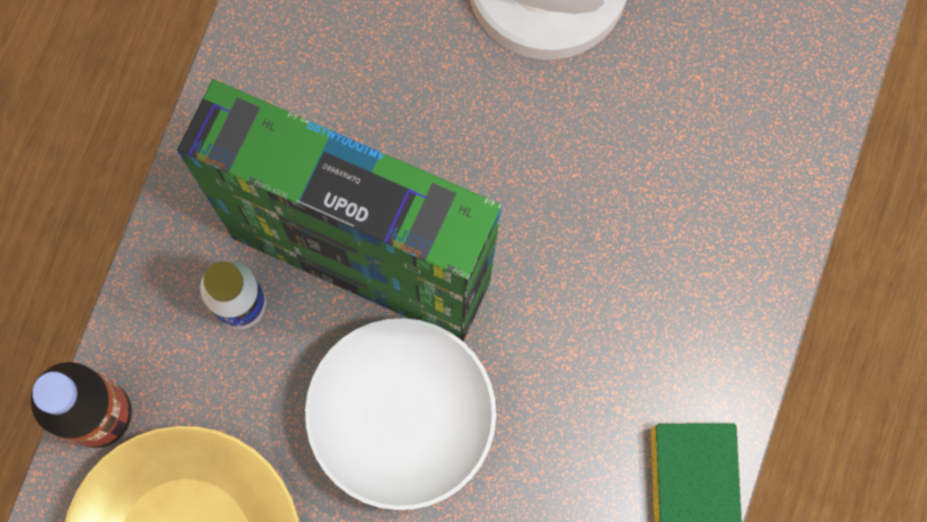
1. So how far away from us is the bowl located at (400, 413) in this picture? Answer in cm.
Close to 133.2 centimeters.
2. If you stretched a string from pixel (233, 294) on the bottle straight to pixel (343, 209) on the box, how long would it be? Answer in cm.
Roughly 21.3 centimeters.
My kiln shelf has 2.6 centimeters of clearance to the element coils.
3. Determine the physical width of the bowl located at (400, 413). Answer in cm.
15.1 centimeters or so.
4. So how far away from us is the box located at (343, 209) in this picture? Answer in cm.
Its depth is about 107.3 centimeters.
